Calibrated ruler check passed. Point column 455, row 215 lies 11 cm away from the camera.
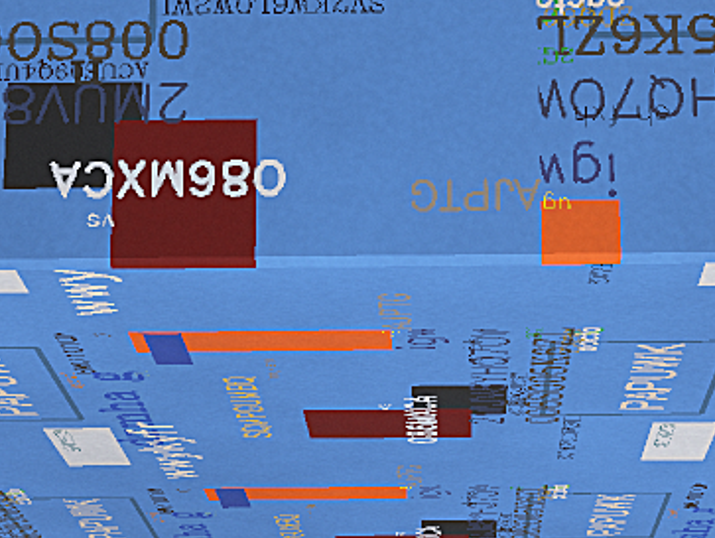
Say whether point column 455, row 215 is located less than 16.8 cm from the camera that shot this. yes
